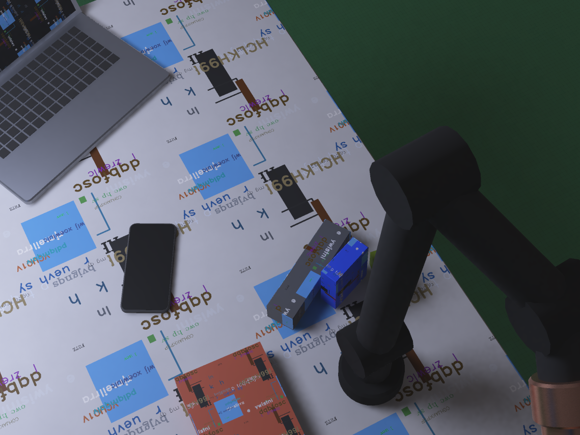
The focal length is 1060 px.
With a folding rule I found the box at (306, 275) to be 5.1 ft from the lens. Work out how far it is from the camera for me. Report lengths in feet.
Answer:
5.1 ft.
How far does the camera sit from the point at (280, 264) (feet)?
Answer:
Roughly 5.3 ft.
